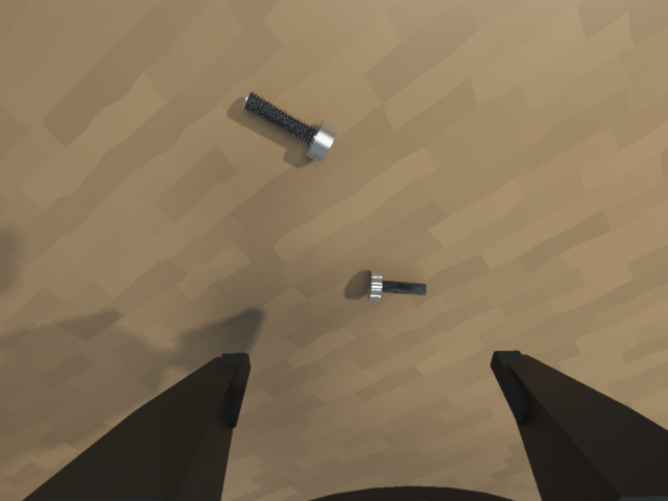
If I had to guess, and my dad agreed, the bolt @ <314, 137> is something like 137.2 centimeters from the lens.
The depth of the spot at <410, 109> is 18.7 centimeters.
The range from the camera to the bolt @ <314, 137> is 18 centimeters.
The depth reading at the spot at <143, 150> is 19.8 centimeters.
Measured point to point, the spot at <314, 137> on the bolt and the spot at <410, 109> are 5.1 centimeters apart.
